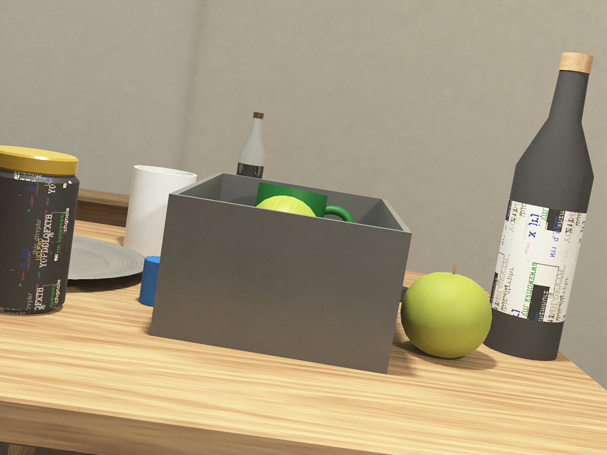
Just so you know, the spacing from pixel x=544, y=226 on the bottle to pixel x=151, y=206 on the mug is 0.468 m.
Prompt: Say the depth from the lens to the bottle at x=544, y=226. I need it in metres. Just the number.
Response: 0.778

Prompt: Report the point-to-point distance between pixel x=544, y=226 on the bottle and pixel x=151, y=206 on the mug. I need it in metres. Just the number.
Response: 0.468

